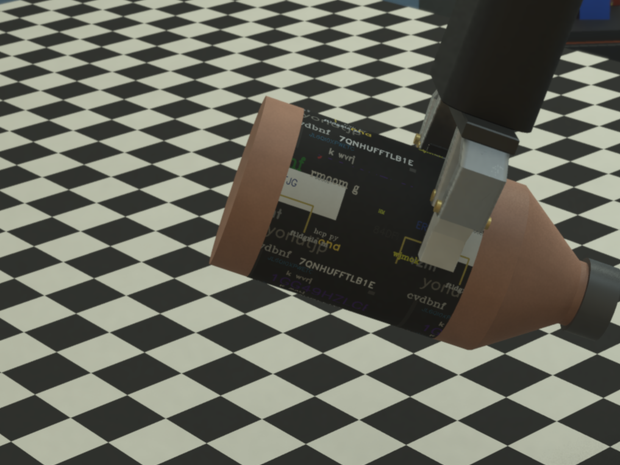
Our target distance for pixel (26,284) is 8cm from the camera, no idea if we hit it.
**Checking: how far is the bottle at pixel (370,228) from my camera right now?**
~61cm

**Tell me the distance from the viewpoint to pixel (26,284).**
~90cm

